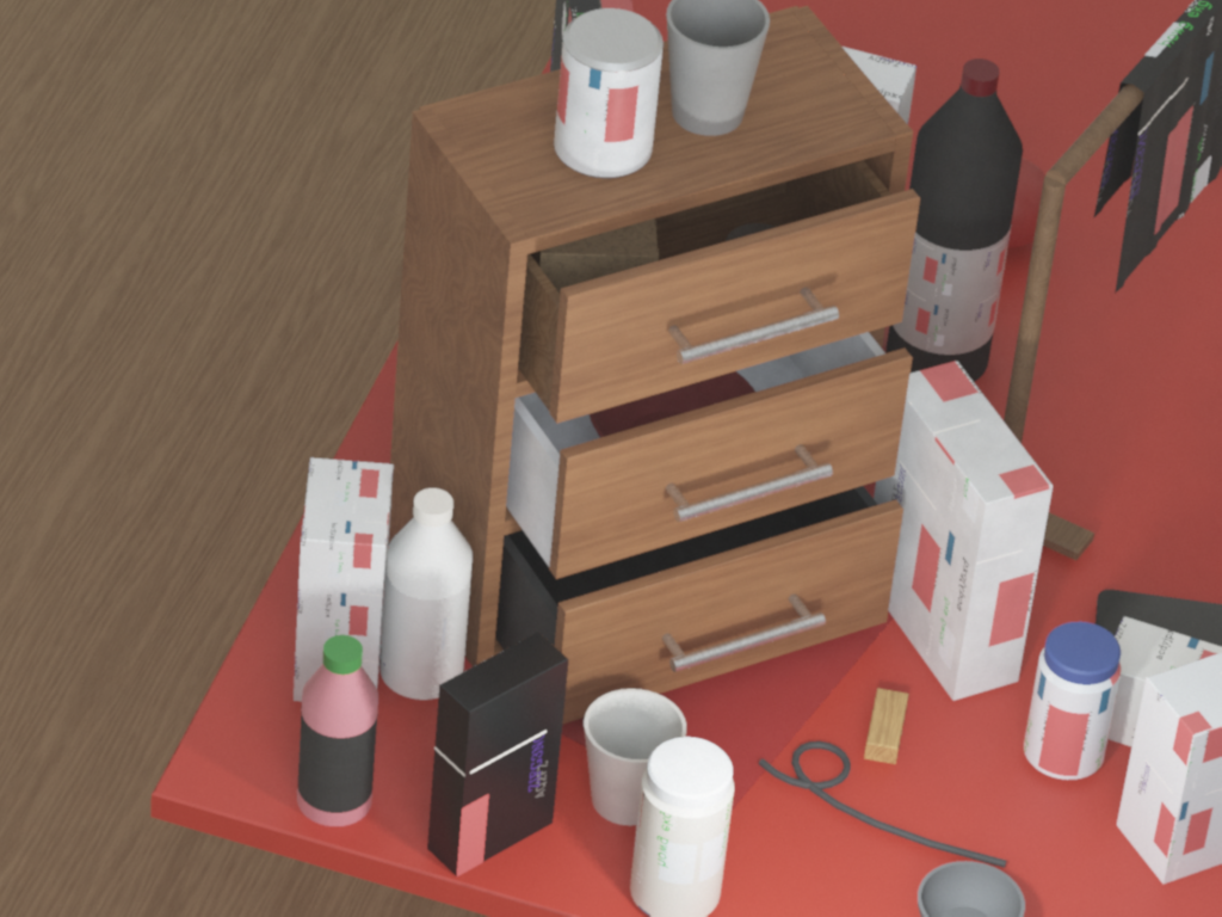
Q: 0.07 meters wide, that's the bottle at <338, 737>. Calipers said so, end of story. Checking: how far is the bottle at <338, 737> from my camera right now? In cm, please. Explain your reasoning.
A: Actual span ≈ 7.0 cm (as stated)
Endpoints: (301, 728), (375, 732)
Apparent span = √((375 - 301)² + (732 - 728)²) = 74 px
Focal length ≈ 5400 px
Distance from the camera = focal length × actual span / apparent span = 5400 × 7.0 / 74 = 510.8 cm
